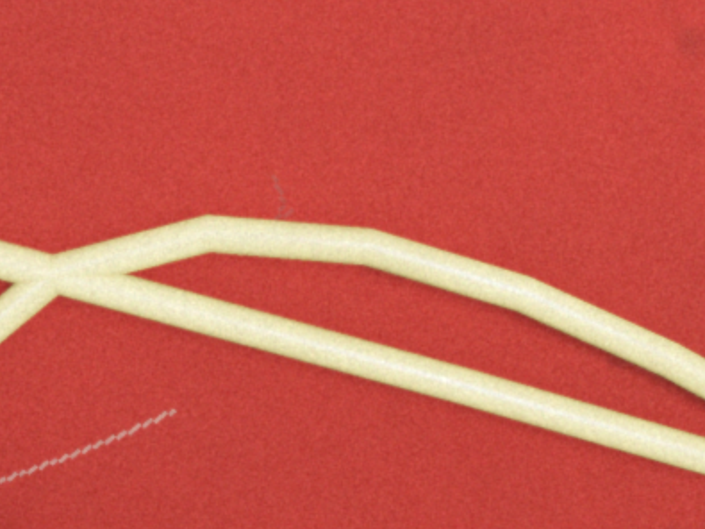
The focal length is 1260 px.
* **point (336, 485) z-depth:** 212 mm
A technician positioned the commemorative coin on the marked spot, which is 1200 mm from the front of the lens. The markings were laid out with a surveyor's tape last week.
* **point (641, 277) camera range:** 210 mm
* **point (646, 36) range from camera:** 202 mm
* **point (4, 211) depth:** 196 mm
